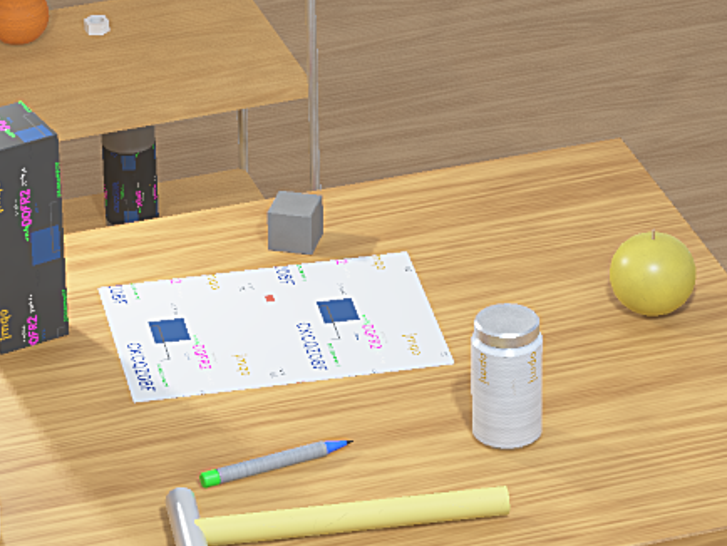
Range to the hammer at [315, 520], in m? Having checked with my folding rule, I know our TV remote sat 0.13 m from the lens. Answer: 4.2
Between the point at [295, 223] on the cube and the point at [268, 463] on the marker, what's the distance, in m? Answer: 0.39
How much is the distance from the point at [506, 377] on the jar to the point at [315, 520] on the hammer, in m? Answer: 0.22
